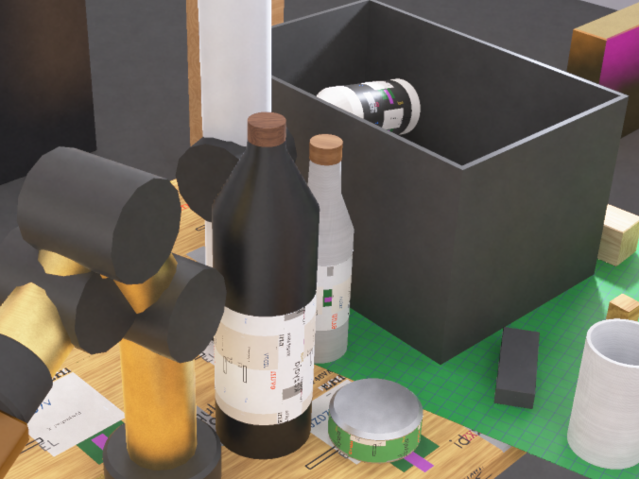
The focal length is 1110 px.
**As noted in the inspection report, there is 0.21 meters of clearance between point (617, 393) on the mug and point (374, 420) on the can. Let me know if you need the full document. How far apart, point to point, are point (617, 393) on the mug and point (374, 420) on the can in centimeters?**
21

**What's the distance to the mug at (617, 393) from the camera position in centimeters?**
95.1

